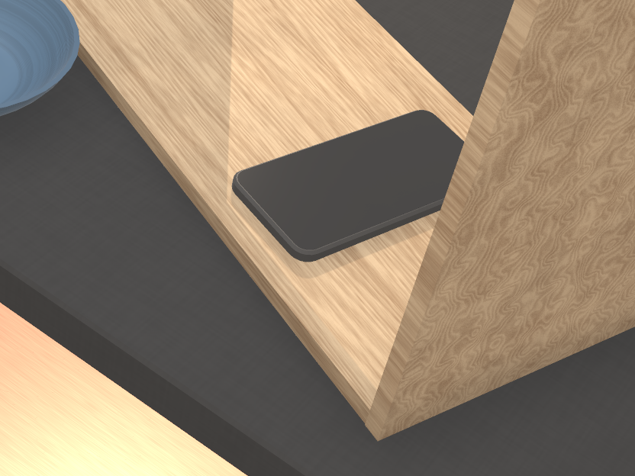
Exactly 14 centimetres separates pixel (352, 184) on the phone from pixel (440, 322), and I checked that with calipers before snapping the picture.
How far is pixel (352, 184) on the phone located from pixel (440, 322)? 14 centimetres
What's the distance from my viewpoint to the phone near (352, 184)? 60 centimetres
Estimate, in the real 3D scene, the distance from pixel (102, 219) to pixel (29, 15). 13.5 centimetres
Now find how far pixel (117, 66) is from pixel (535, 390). 26.2 centimetres
